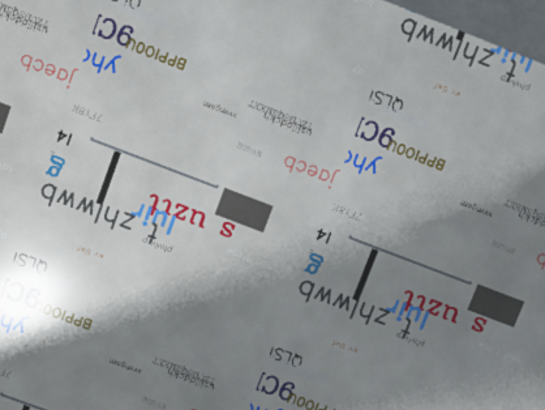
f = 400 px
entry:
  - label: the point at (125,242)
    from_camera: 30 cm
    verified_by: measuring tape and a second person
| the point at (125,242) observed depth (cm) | 30 |
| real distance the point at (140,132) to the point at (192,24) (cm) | 9 |
